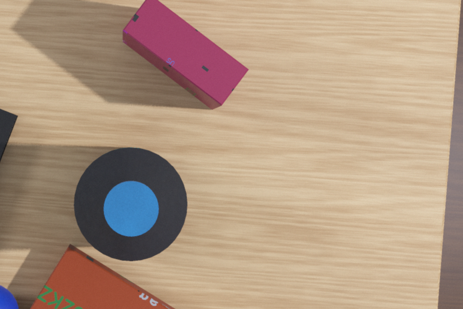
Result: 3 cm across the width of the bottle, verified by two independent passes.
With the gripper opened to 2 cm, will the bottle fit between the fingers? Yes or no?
no
